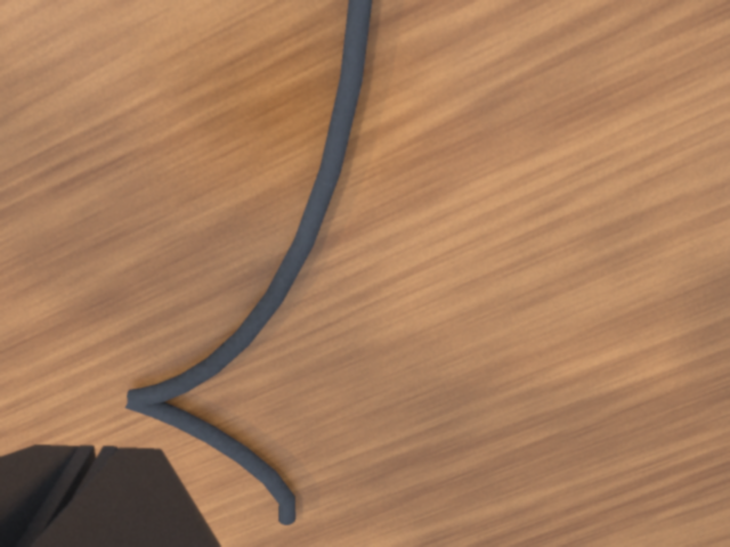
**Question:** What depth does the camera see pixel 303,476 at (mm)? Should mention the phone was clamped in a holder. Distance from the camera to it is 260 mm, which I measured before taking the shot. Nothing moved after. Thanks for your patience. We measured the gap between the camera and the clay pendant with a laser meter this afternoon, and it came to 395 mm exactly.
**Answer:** 260 mm

